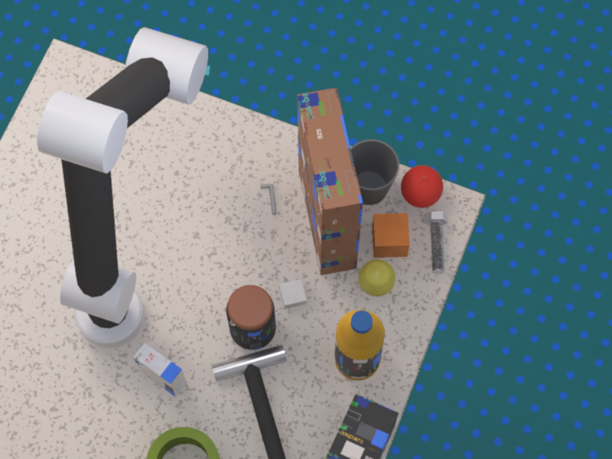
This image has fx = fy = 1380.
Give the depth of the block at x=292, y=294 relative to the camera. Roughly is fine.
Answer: 2.1 metres
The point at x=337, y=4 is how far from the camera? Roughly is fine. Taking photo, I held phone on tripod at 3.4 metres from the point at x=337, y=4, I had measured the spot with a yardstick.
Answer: 3.4 metres
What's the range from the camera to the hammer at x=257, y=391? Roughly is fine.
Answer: 2.1 metres
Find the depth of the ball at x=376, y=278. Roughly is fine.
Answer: 2.1 metres
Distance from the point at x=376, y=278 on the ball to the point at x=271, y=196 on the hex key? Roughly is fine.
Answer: 0.2 metres
